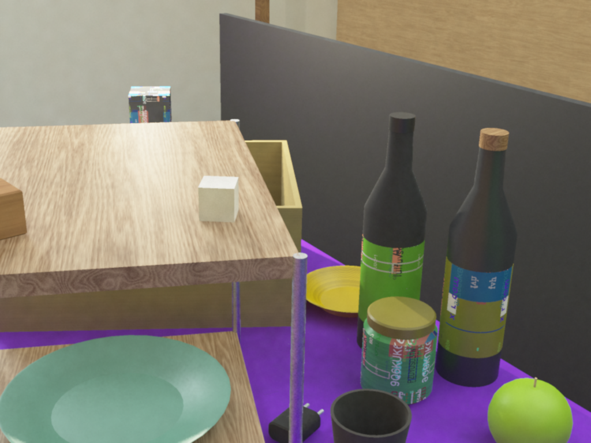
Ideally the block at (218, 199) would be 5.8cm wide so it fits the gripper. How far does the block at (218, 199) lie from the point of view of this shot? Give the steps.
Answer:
Physical size ≈ 3.1 cm
Edges: (198, 199), (238, 199)
Apparent size = 238 - 198 = 40 px
Focal length ≈ 800 px
Depth = focal length * physical size / apparent size = 800 * 3.1 / 40 = 62.0 cm
